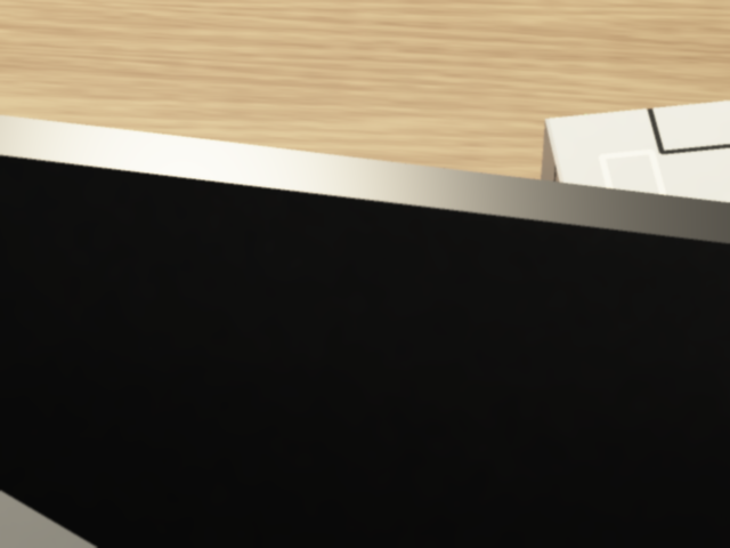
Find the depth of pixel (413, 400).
39.5 cm

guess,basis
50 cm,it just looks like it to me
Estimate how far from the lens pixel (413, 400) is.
39.5 cm

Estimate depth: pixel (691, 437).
39 cm

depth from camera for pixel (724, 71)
60.5 cm

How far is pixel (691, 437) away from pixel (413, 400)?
5 cm

